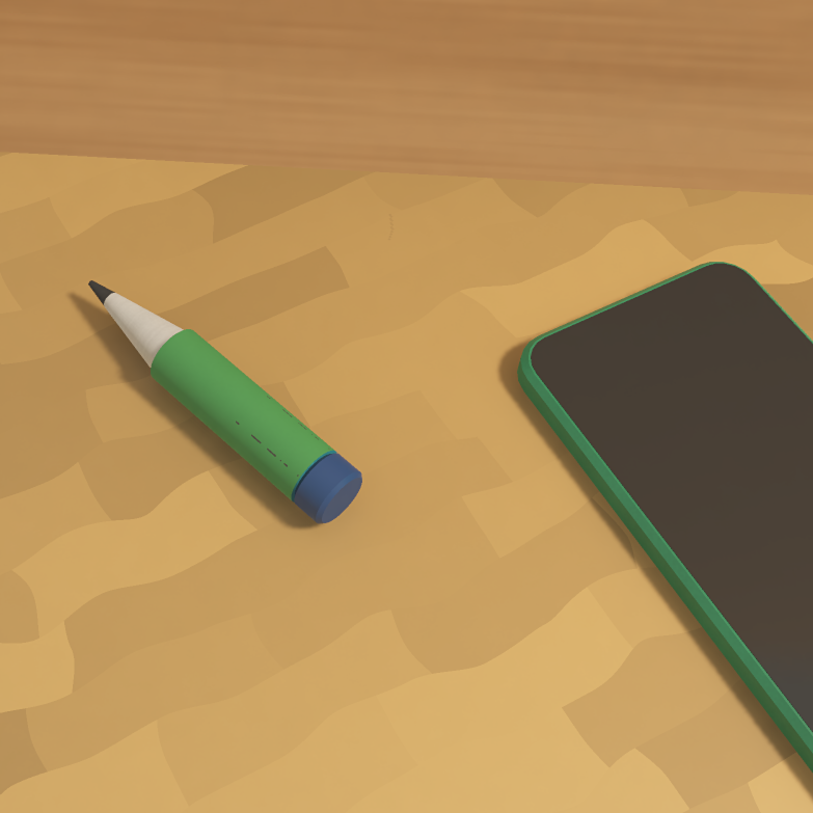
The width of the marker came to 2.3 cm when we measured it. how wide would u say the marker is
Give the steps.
Physical span ~ 2.3 cm (as stated)
Answer: 2.3 cm
